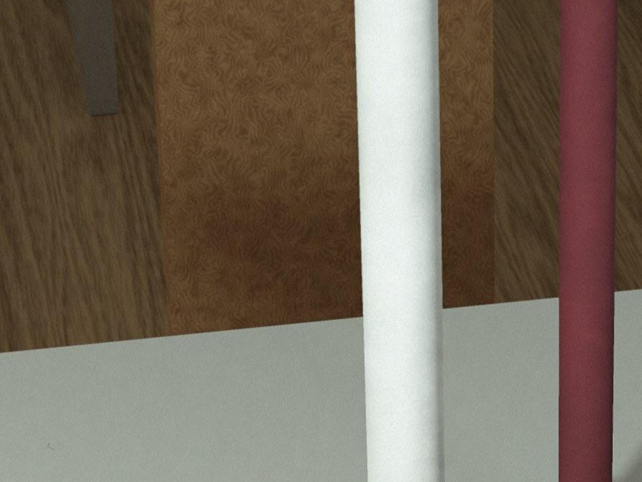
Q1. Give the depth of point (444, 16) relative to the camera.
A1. 254.8 centimeters

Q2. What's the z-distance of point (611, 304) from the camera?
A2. 126.4 centimeters

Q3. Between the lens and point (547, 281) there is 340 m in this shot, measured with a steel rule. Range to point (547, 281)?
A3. I think there's been a mix-up: it looks like 343.4 centimeters, not 340 m.

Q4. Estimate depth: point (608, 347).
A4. 127.1 centimeters

